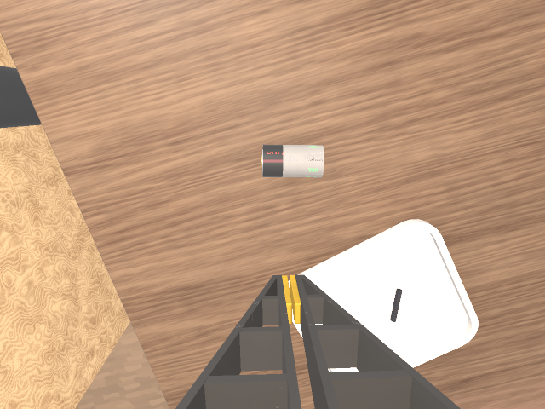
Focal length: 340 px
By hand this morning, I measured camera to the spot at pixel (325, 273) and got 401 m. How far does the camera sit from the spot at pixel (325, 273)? It looks closer to 401 mm, so I'd double-check that 401 m.
